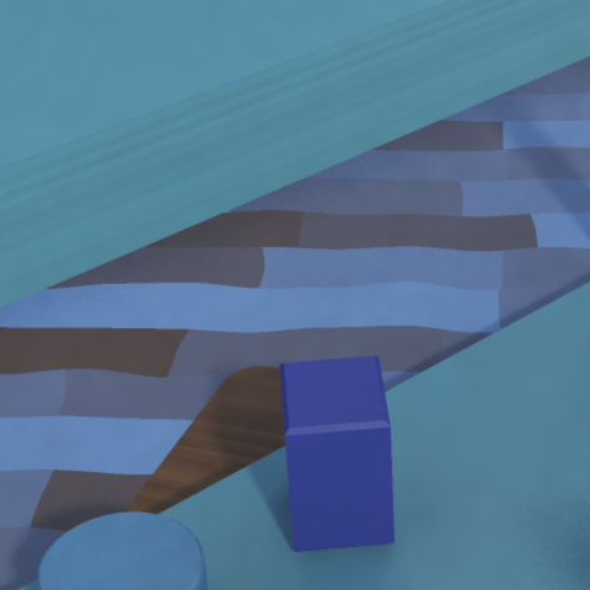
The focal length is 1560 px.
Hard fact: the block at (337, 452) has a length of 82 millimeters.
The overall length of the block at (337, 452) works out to 82 millimeters.
